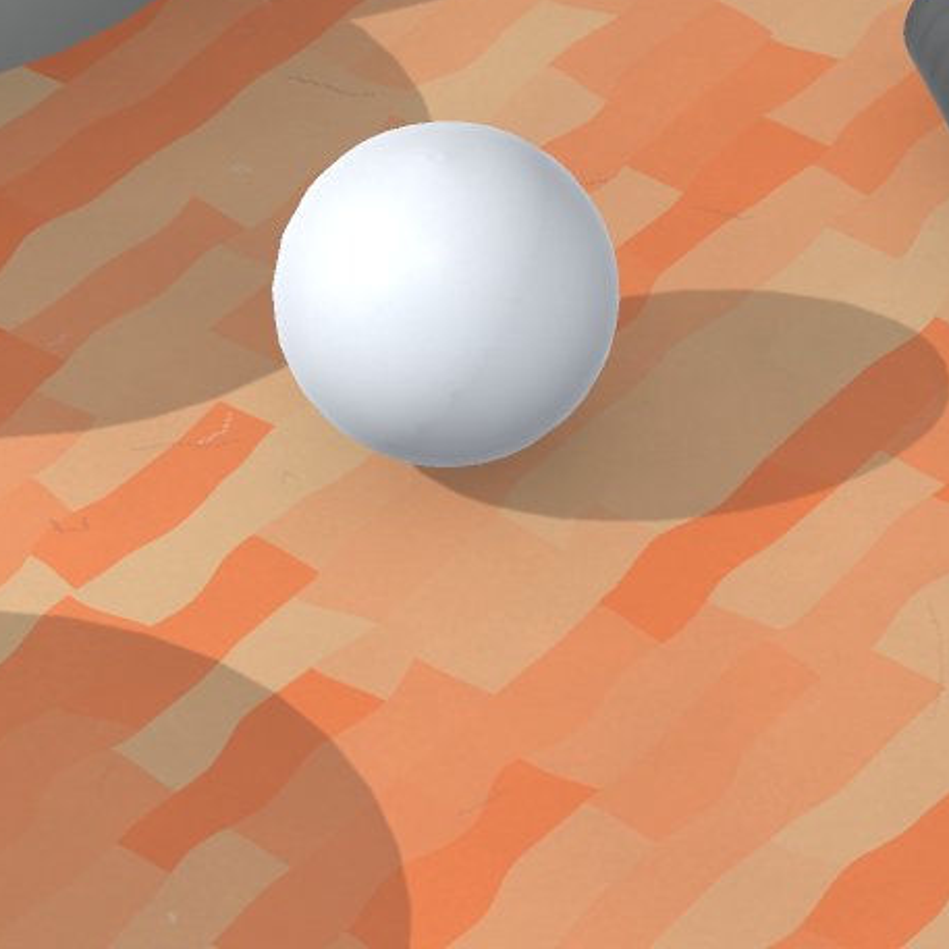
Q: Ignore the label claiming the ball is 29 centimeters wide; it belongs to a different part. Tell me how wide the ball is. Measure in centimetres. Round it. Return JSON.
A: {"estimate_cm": 4}
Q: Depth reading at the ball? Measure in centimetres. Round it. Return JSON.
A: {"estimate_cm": 60}
